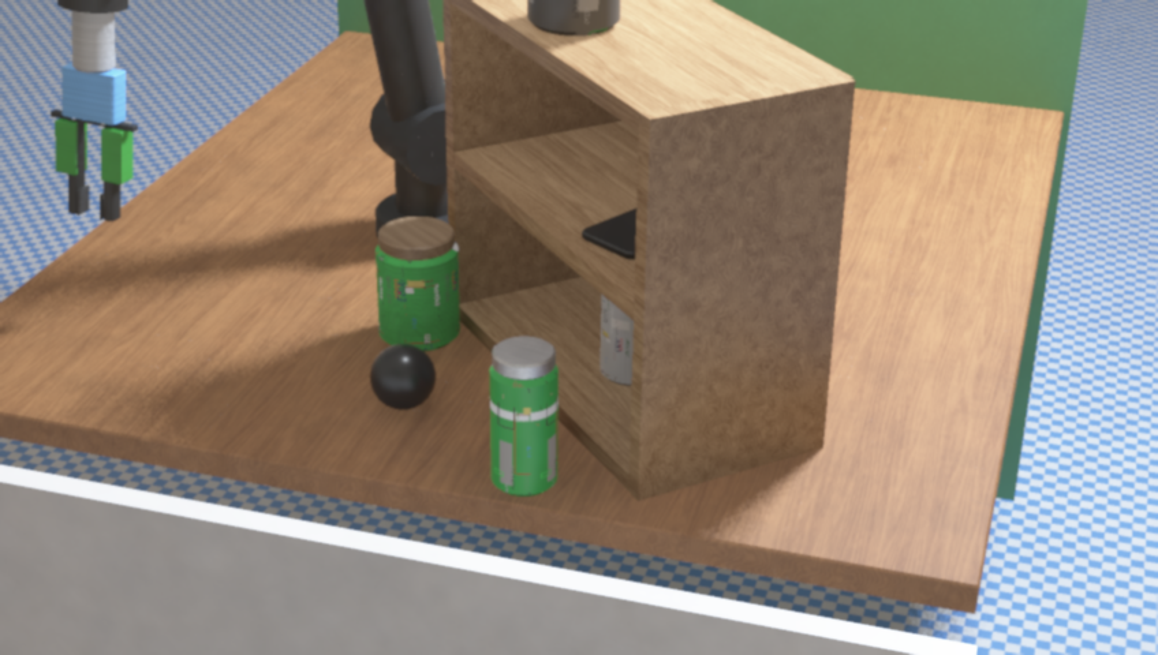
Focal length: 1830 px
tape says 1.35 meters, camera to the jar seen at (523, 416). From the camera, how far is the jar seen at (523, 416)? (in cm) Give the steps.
Distance from the camera = 135.0 cm (your figure)
Answer: 135.0 cm
